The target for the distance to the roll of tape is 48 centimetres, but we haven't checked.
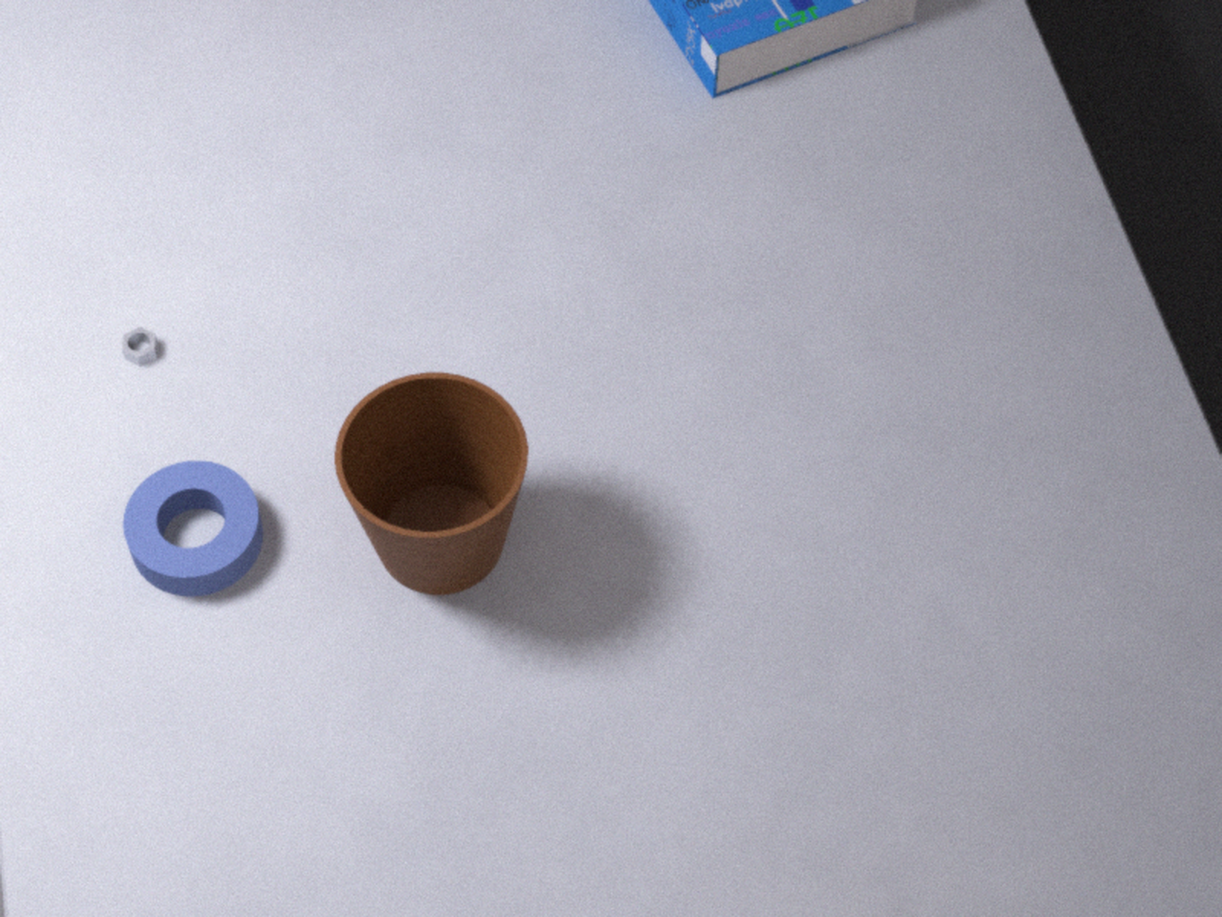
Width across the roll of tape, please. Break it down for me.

Depth: about 102.6 cm
Opposite edges: (130, 549), (256, 507)
Size in the image = sqrt((256 - 130)^2 + (549 - 507)^2) = 133 px
Focal length: about 2200 px
Physical size = depth * size in the image / focal length = 102.6 * 133 / 2200 = 6.2 cm
